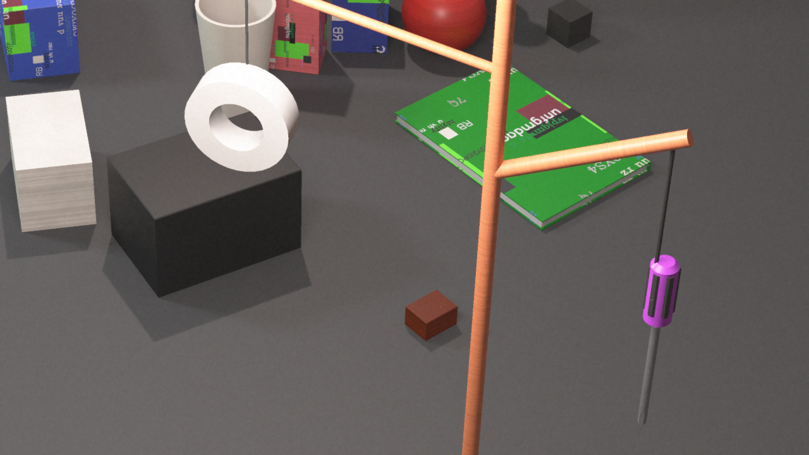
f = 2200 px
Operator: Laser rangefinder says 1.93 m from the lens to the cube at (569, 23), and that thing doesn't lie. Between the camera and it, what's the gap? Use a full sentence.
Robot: The range from the camera to the cube at (569, 23) is 1.93 m.
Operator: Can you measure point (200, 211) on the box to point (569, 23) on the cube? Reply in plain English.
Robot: Straight-line distance, point (200, 211) on the box to point (569, 23) on the cube: 0.44 m.
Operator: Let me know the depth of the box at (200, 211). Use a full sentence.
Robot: The z-distance from the camera to the box at (200, 211) is 1.65 m.
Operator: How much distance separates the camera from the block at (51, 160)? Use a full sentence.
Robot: The depth of the block at (51, 160) is 1.7 m.
